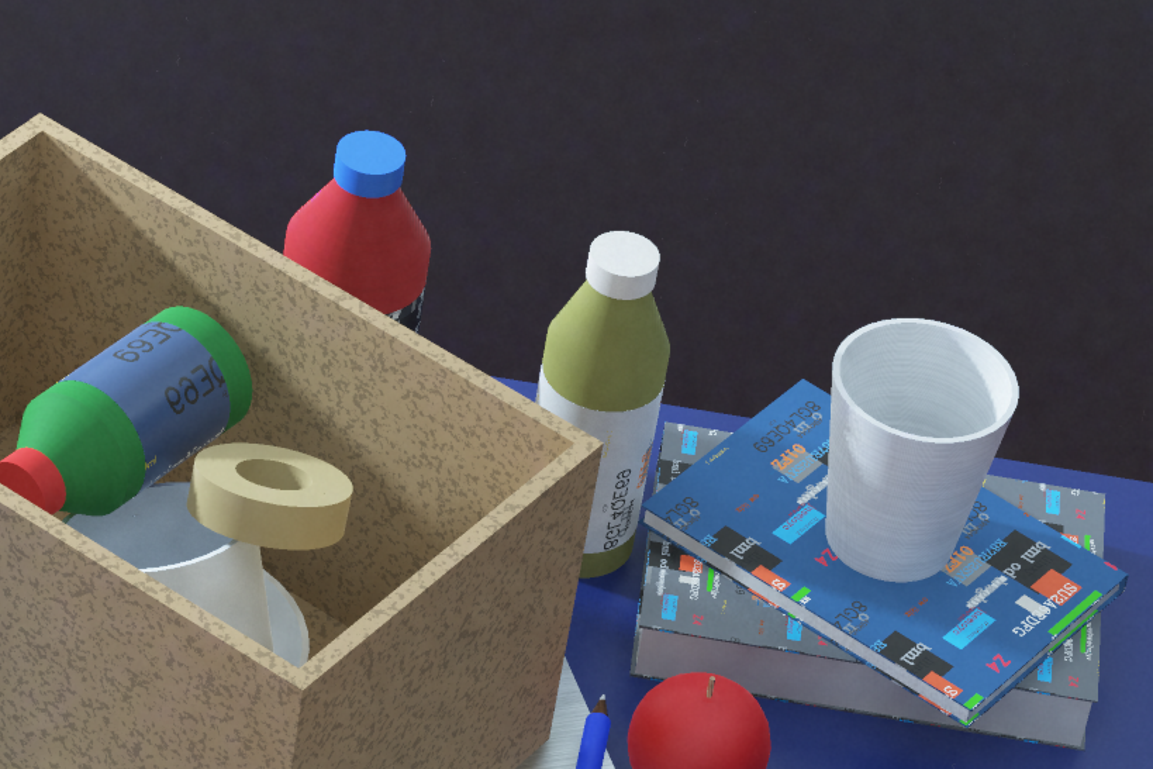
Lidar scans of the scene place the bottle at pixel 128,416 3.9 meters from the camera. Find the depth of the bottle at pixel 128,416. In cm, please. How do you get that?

Depth = 390.0 cm (from the question)
No estimate is needed, so the answer is 390.0 cm.
